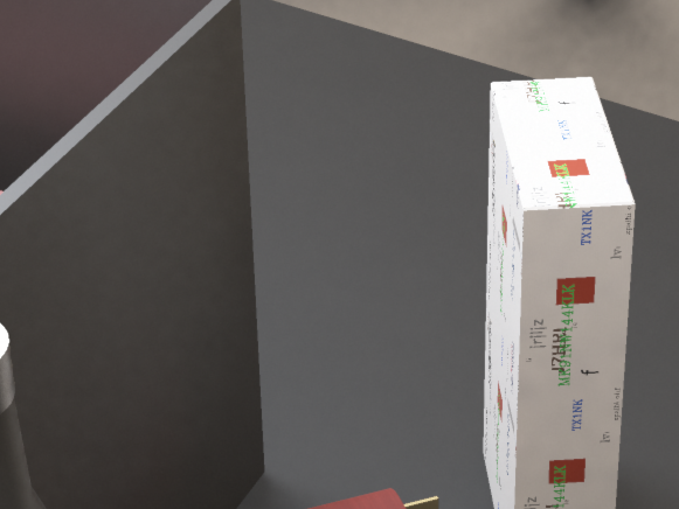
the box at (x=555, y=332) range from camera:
77.3 cm
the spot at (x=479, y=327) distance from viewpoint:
99 cm
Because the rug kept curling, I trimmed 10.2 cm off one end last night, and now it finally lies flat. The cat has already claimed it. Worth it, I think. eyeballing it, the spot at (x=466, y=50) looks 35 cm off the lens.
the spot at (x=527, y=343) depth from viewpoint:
77.5 cm
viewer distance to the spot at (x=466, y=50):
314.7 cm
